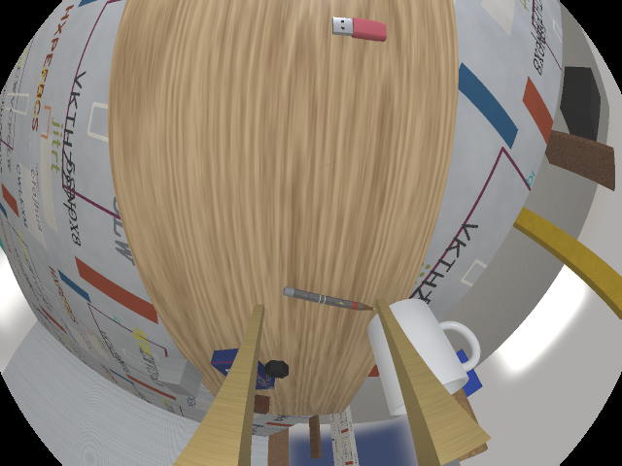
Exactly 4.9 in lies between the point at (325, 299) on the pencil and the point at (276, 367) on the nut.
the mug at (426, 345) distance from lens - 5.3 in
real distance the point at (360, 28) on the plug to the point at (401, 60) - 1.4 in
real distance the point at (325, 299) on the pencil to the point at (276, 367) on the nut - 4.9 in
